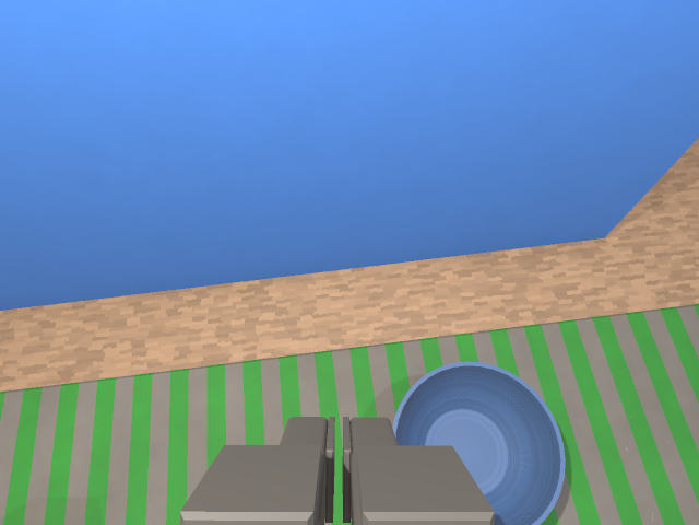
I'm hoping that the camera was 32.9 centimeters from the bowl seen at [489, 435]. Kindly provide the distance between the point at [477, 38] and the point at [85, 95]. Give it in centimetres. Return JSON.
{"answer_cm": 45.6}
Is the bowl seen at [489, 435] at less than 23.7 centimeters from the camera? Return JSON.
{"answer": false}
